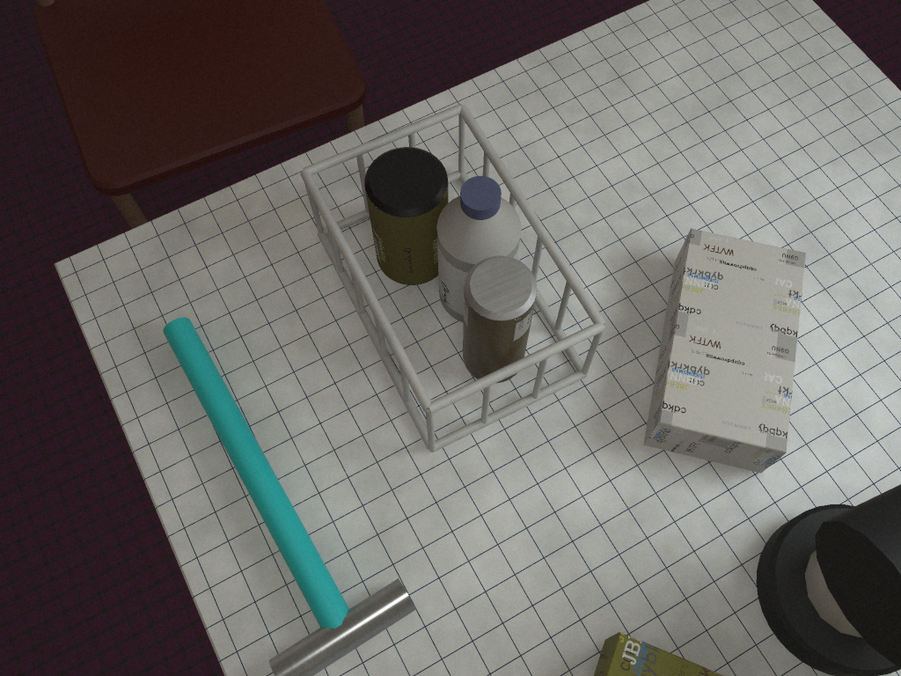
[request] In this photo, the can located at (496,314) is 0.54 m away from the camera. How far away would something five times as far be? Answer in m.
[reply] 2.7 m
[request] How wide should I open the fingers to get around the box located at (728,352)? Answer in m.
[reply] Approx. 0.092 m
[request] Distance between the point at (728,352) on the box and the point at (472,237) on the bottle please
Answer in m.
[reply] Approx. 0.199 m
